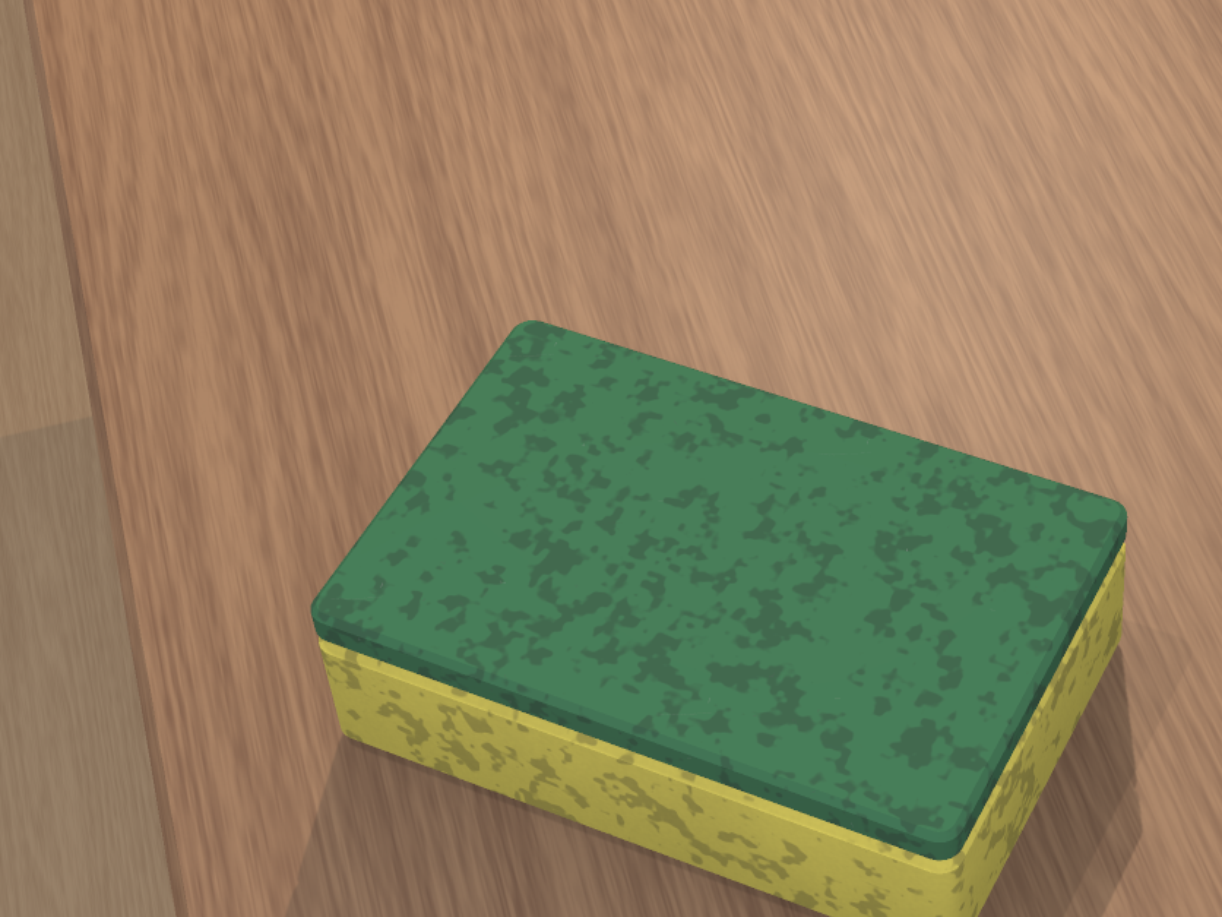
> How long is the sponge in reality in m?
0.103
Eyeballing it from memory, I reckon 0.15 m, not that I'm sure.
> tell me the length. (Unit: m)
0.103
